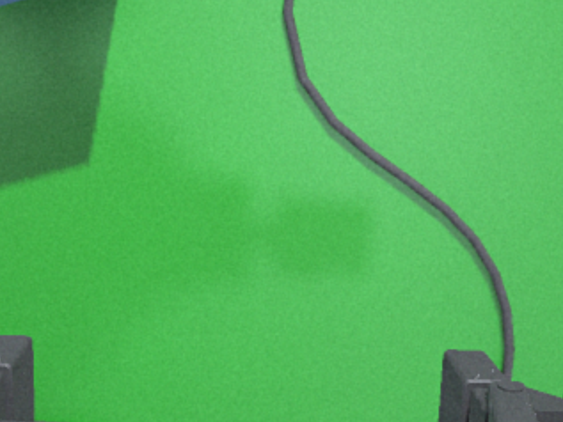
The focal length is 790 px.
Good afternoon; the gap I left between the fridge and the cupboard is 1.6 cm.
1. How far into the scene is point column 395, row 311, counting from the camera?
30 cm
